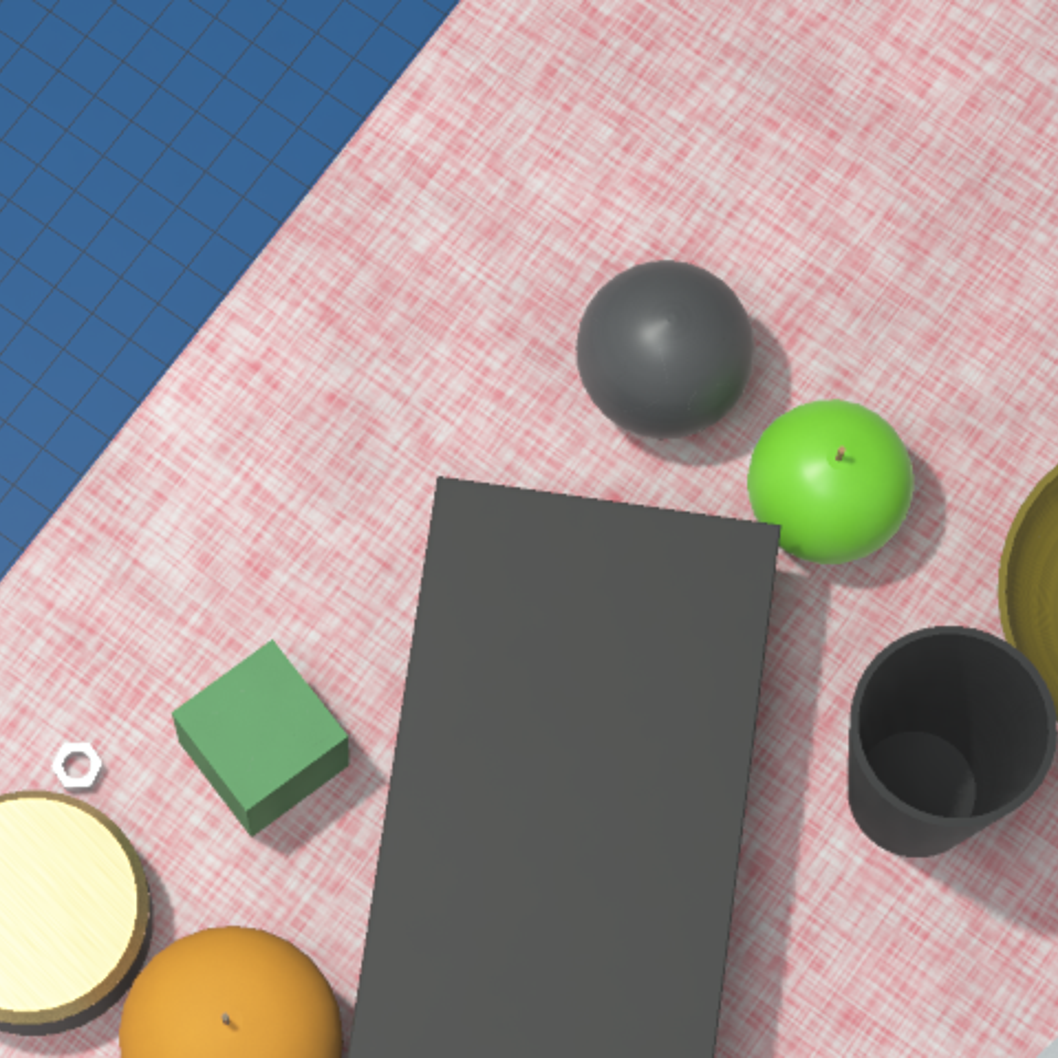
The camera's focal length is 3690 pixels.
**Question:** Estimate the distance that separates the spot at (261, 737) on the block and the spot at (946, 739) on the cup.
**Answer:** 0.25 metres

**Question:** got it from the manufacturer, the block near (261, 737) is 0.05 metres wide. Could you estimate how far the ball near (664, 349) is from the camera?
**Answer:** 1.39 metres

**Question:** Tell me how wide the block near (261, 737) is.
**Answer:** 0.05 metres

